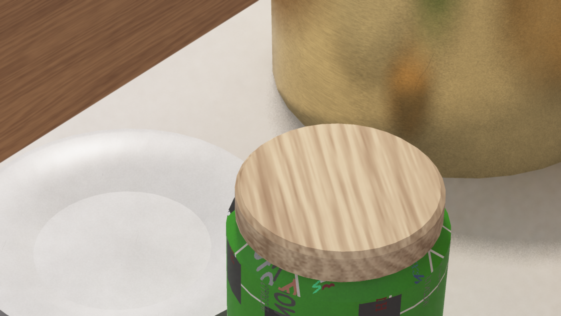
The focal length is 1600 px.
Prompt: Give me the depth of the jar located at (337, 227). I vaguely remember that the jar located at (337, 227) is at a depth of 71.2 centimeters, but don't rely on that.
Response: 58.5 centimeters

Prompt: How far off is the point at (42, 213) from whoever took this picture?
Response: 76.4 centimeters

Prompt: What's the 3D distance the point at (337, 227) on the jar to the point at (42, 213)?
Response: 22.5 centimeters

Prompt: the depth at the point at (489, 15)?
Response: 73.5 centimeters

